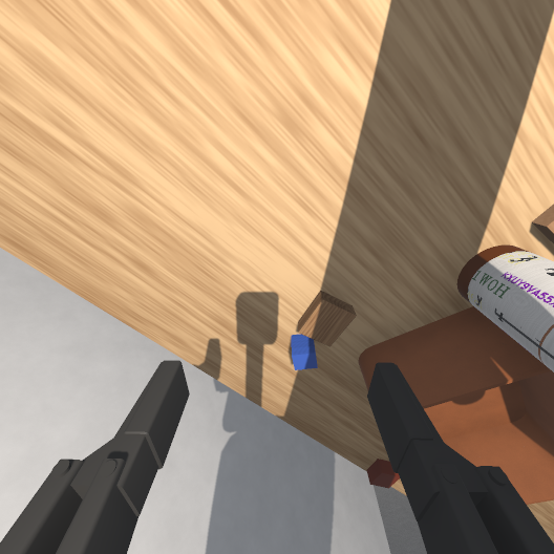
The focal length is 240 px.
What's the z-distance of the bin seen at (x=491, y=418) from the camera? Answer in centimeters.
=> About 30.8cm
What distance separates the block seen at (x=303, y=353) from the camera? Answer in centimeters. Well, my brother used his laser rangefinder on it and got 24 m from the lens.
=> Roughly 23.7cm. The 24 m figure must have the wrong number or unit.
